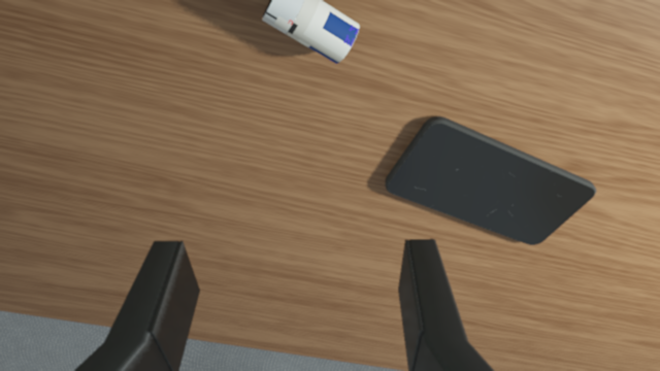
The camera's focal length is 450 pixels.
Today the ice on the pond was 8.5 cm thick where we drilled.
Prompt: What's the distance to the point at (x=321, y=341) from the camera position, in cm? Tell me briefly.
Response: Roughly 50 cm.

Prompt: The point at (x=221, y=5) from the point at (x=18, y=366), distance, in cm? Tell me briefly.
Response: About 263.7 cm.

